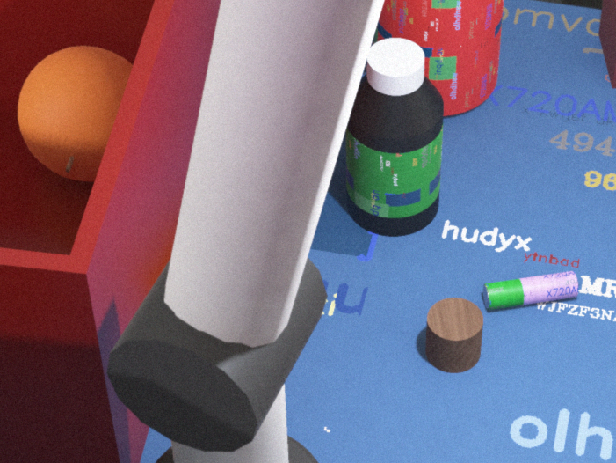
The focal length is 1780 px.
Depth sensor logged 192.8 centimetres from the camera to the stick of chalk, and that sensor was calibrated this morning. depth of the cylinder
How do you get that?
Physical size ≈ 2.9 cm
Opposite edges: (426, 334), (482, 336)
Apparent size = √((482 - 426)² + (336 - 334)²) = 56 px
Distance from the camera = focal length × physical size / apparent size = 1780 × 2.9 / 56 = 92.2 cm
